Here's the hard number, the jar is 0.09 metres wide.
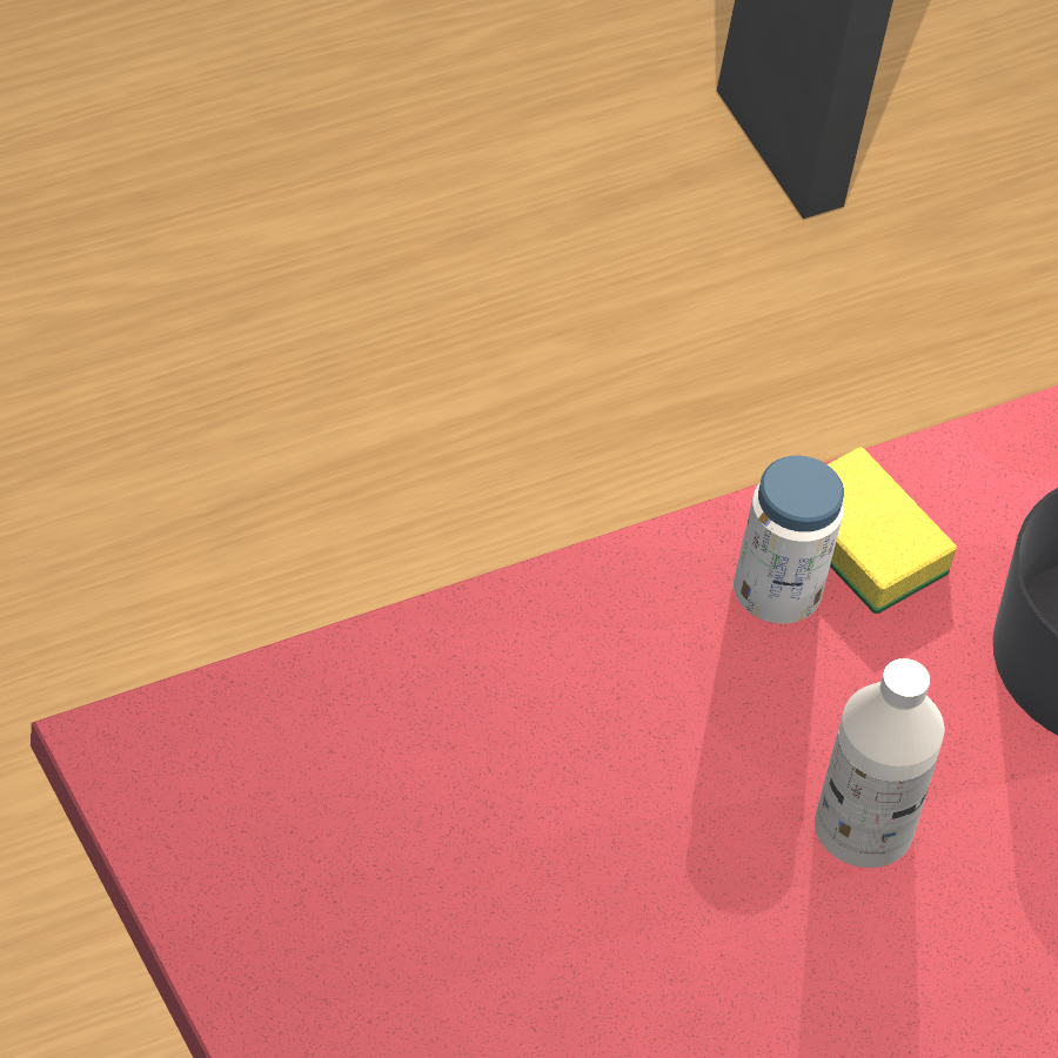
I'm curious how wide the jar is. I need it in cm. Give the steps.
Actual size = 9.0 cm, as given
So the width is 9.0 cm.
